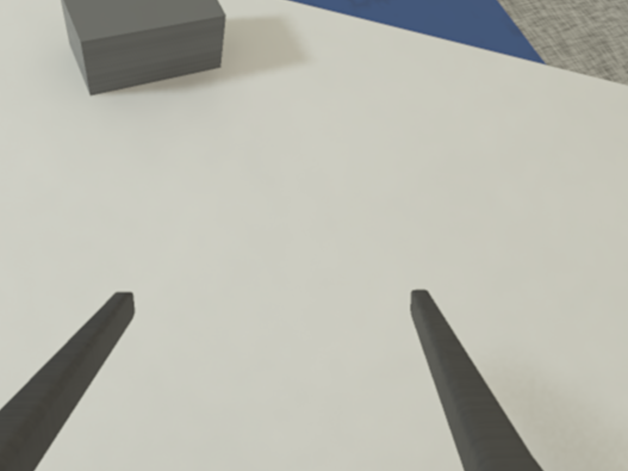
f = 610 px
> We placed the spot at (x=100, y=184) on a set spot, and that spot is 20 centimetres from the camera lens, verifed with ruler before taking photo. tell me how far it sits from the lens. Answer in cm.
20 centimetres
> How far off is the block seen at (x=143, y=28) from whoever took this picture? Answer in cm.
19.9 centimetres
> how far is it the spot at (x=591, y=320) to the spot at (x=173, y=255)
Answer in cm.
14.7 centimetres
